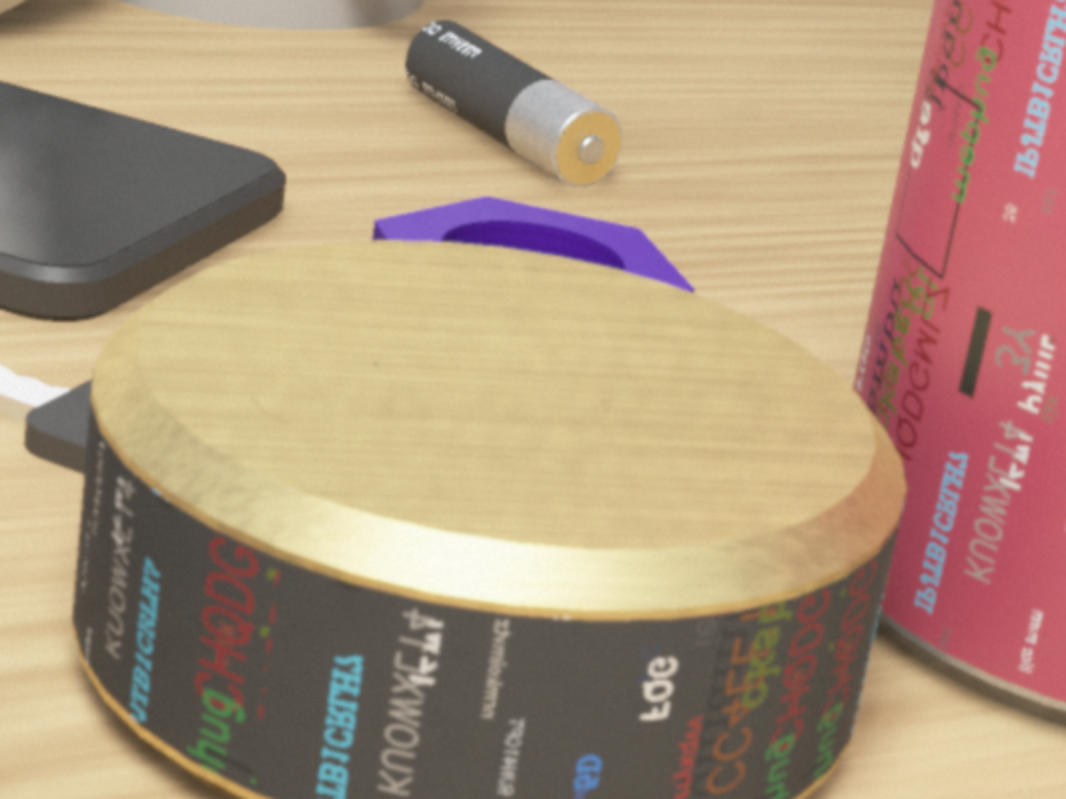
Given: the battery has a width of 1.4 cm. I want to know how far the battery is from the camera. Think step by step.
Actual span ~ 1.4 cm (your figure)
Endpoints: (492, 137), (533, 68)
Apparent span = sqrt((533 - 492)**2 + (137 - 68)**2) = 80 px
Focal length ~ 2600 px
Depth = focal length * actual span / apparent span = 2600 * 1.4 / 80 = 45.5 cm
